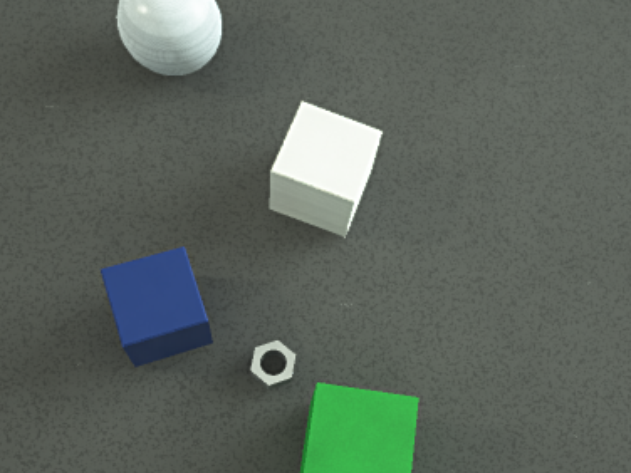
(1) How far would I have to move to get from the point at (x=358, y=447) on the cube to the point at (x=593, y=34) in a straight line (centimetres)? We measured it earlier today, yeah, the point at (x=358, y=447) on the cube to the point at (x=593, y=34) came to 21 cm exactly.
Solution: 21
